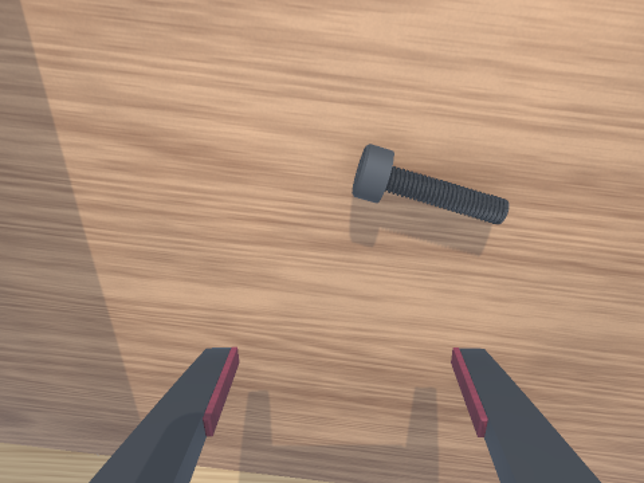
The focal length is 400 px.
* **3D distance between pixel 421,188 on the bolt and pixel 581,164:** 47 millimeters.
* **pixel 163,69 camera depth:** 109 millimeters.
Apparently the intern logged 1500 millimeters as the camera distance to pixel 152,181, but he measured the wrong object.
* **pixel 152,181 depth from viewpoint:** 129 millimeters.
